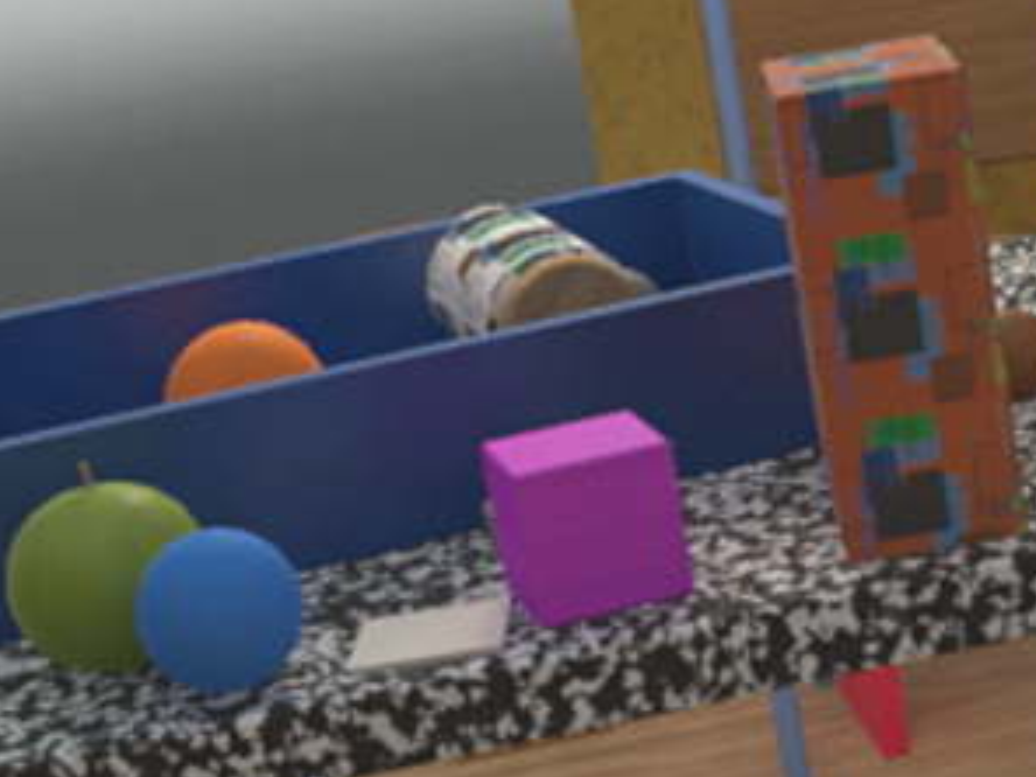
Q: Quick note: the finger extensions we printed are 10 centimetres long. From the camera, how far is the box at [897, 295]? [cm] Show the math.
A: True span ≈ 6.7 cm
Endpoints: (803, 313), (993, 283)
Span in the image = √((993 - 803)² + (313 - 283)²) = 192 px
Focal length ≈ 2850 px
Depth = focal length · true span / span in the image = 2850 · 6.7 / 192 = 99.5 cm
